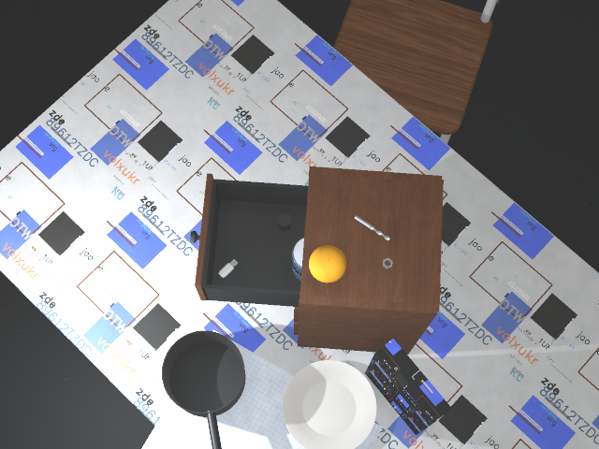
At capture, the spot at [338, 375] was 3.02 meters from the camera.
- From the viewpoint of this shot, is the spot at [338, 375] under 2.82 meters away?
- no
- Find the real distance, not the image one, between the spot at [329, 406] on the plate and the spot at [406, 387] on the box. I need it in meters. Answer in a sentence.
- I get 0.43 meters.
